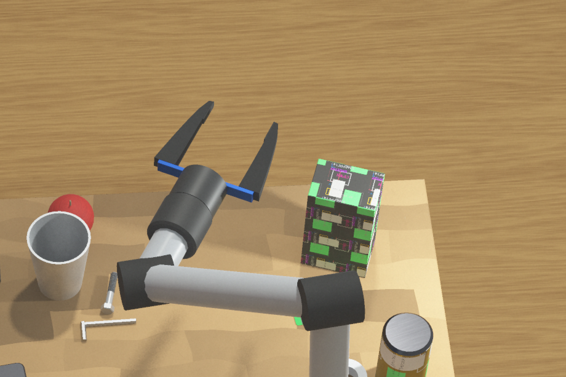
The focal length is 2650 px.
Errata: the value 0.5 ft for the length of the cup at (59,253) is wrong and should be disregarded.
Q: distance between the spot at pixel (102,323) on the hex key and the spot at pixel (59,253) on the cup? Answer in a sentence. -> The vector from the spot at pixel (102,323) on the hex key to the spot at pixel (59,253) on the cup has a length of 0.4 ft.
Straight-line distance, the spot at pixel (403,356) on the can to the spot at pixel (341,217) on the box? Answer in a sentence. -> The segment joining the spot at pixel (403,356) on the can and the spot at pixel (341,217) on the box has a length of 0.7 ft.
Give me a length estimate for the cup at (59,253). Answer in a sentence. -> The overall length of the cup at (59,253) works out to 0.4 ft.
